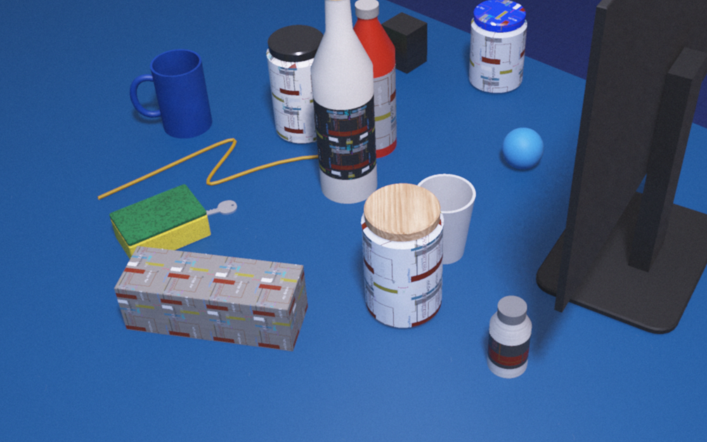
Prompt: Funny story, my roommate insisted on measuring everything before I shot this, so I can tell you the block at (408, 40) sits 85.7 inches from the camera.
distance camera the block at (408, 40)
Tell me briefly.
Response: The stated value is 85.7 inches.

